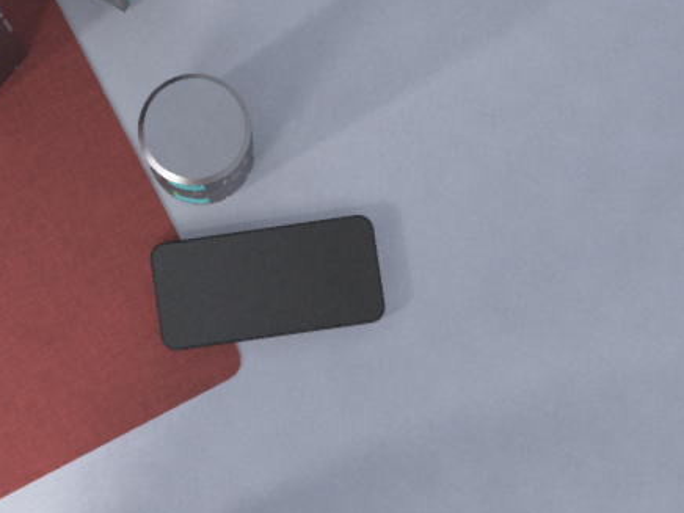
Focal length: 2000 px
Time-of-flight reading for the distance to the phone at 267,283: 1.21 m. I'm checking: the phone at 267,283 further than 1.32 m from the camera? No.
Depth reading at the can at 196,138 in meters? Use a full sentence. Seen from the camera, the can at 196,138 lies at a depth of 1.13 m.
